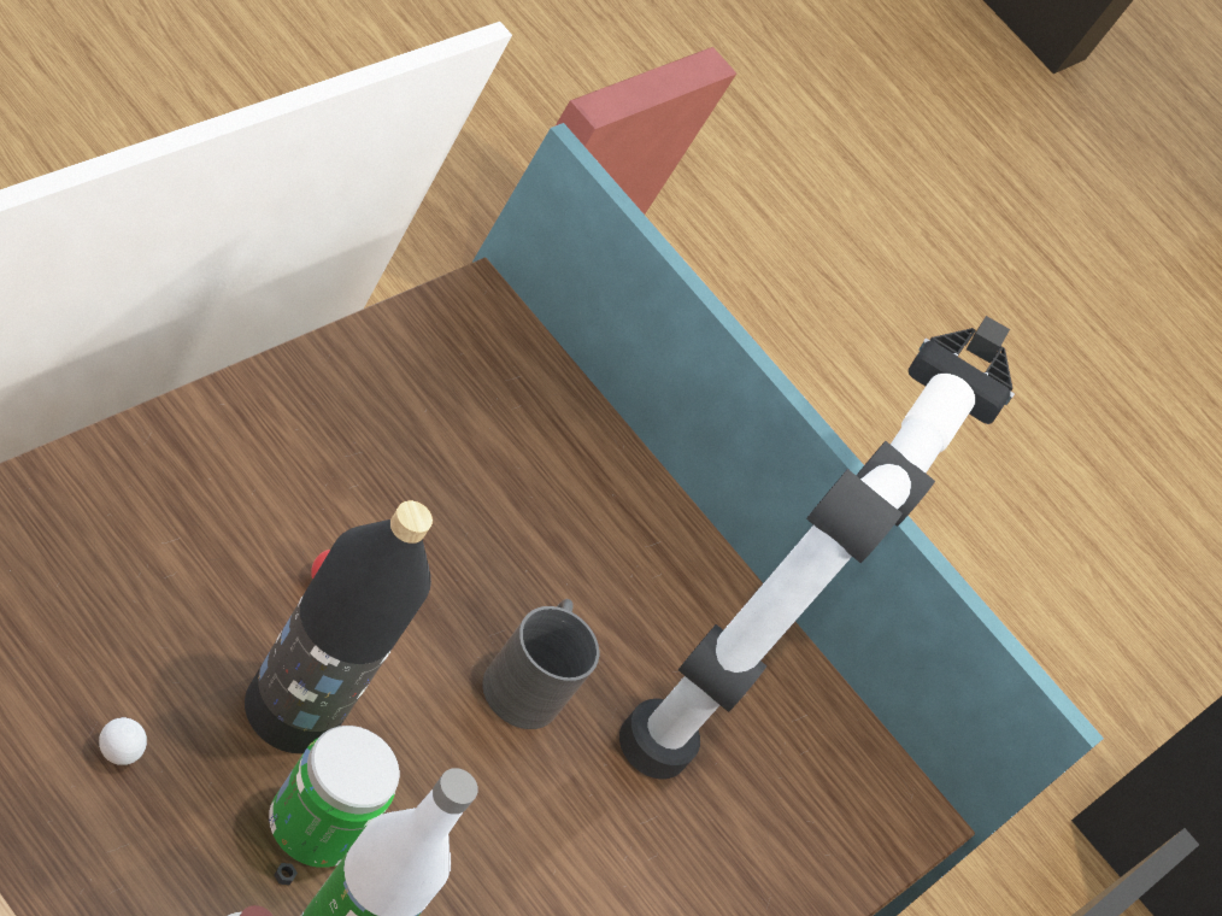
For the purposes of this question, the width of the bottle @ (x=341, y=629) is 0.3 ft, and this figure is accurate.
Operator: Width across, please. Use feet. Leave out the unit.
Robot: 0.3
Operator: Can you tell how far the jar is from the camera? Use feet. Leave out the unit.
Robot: 6.9
